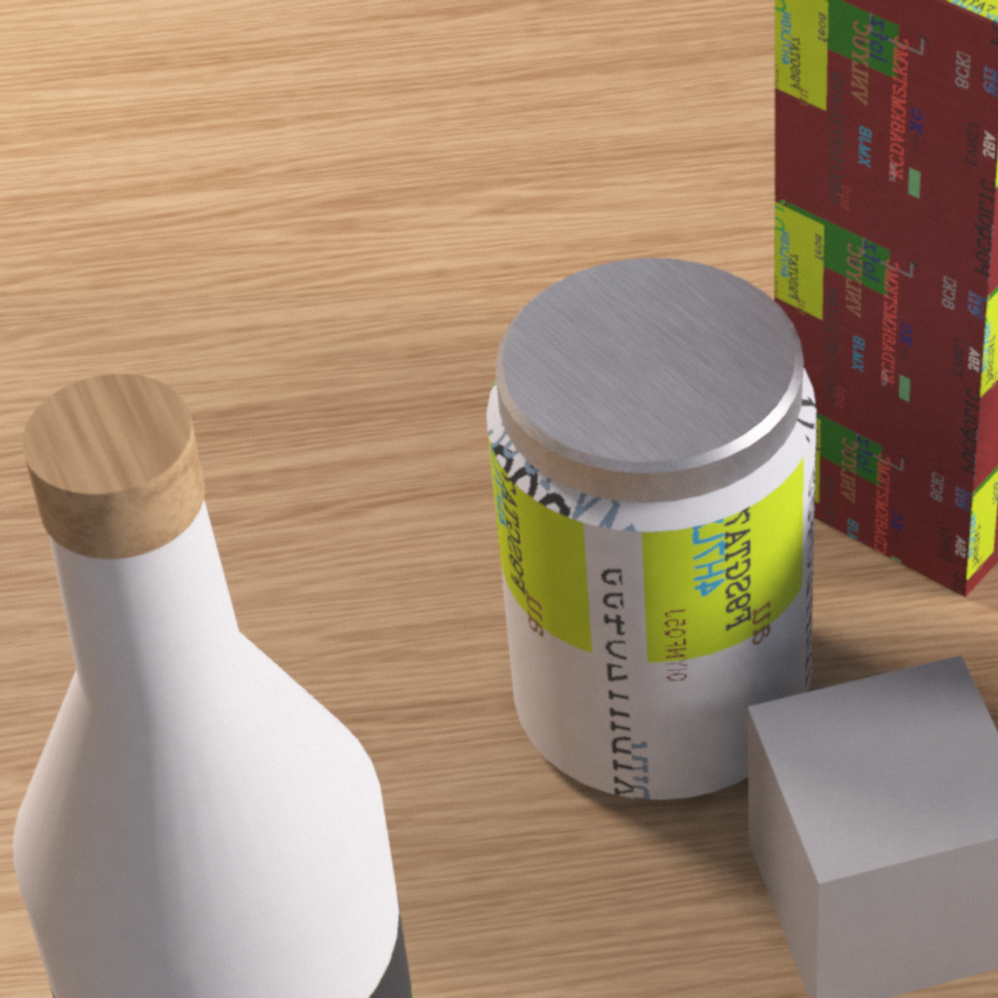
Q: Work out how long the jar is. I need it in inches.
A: about 6.1 in
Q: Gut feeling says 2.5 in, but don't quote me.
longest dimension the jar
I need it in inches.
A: about 6.1 in
